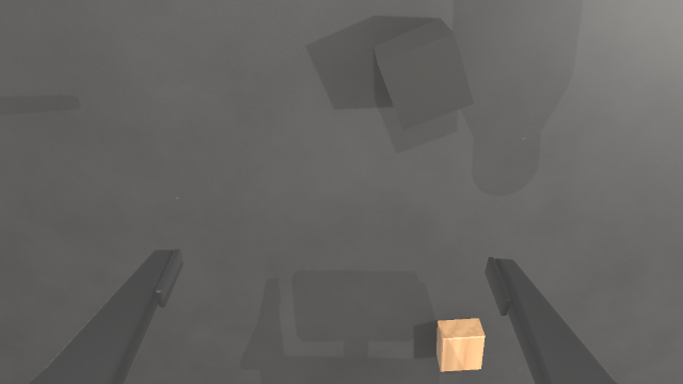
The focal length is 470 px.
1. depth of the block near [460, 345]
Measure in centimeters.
Around 28.8 cm
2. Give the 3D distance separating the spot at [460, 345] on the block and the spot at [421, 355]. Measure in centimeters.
Around 3.8 cm
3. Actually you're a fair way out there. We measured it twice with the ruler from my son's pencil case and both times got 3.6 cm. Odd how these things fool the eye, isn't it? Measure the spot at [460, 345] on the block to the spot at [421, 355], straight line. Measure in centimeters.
3.6 cm
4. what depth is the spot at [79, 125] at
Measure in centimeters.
Around 21.3 cm
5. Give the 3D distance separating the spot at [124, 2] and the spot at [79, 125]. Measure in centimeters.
Around 6.2 cm
